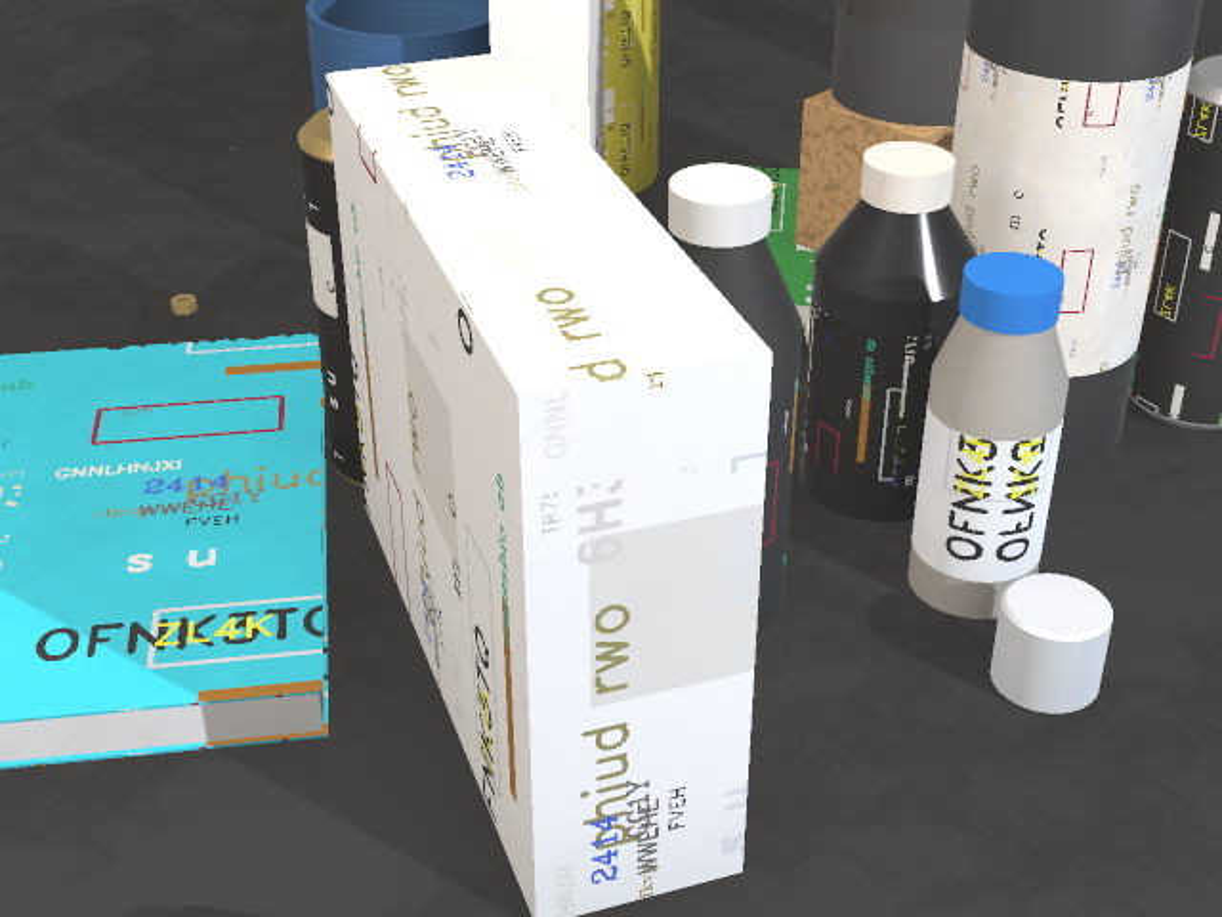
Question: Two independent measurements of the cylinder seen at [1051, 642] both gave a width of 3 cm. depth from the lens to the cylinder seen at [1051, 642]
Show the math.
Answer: Physical size: about 3.0 cm (from the question)
Edges: (995, 634), (1104, 652)
Size in pixels = sqrt((1104 - 995)^2 + (652 - 634)^2) = 110 px
Focal length: about 1710 px
Distance from the camera = focal length * physical size / size in pixels = 1710 * 3.0 / 110 = 46.6 cm
